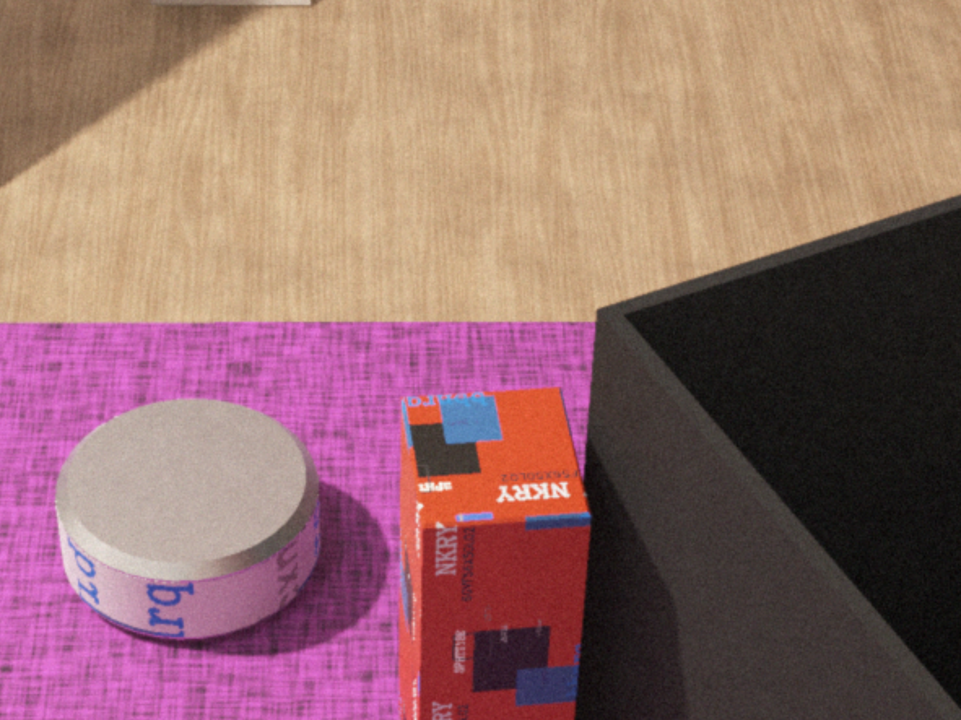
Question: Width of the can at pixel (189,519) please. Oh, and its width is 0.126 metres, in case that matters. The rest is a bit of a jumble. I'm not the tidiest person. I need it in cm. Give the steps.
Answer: Real size ≈ 12.6 cm (your figure)
Answer: 12.6 cm
